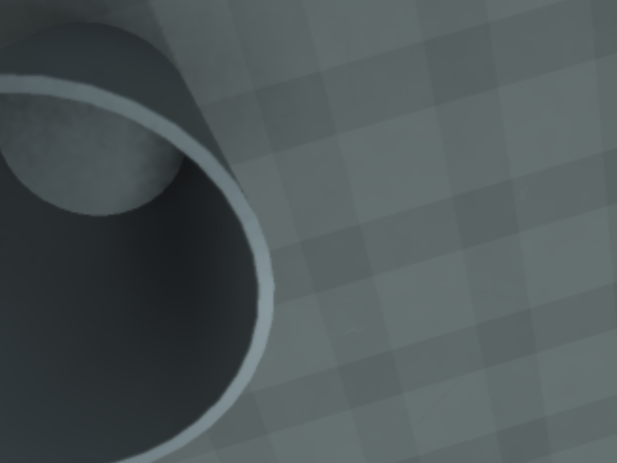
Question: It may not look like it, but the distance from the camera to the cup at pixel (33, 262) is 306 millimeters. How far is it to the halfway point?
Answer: 153 millimeters

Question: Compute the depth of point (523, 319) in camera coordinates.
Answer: 405 millimeters

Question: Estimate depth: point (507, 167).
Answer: 368 millimeters

